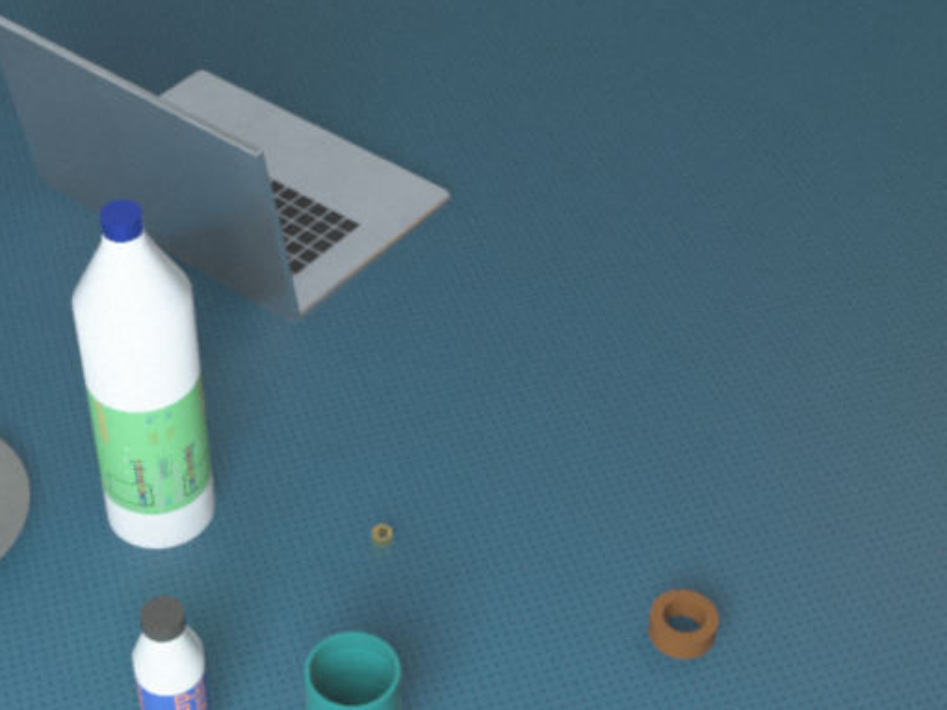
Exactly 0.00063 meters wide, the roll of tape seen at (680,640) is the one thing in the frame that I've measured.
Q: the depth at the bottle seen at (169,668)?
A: 1.28 meters
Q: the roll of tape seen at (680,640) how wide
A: Roughly 0.05 meters. The 0.00063 meters figure must have the wrong number or unit.
